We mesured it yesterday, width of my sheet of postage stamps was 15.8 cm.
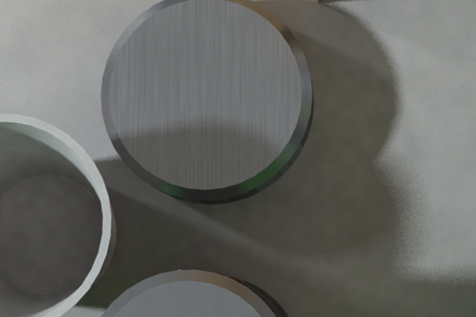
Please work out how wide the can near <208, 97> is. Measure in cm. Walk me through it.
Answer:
Distance from the camera ≈ 68.2 cm
Endpoints: (120, 36), (296, 158)
Size in pixels = √((296 − 120)² + (158 − 36)²) = 214 px
Focal length ≈ 1700 px
True size = distance from the camera × size in pixels / focal length = 68.2 × 214 / 1700 = 8.6 cm
